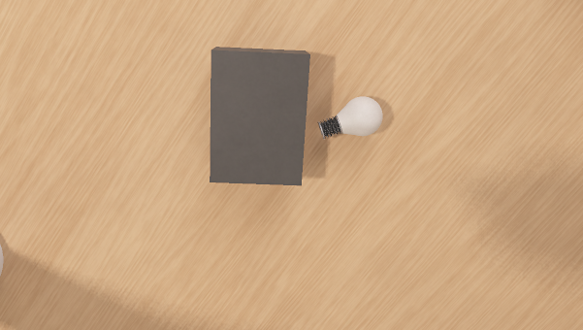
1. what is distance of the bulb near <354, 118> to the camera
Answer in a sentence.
The distance from the camera to the bulb near <354, 118> is 12.4 inches.
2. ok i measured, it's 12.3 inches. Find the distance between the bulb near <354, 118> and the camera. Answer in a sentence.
The bulb near <354, 118> is at a depth of 12.3 inches.
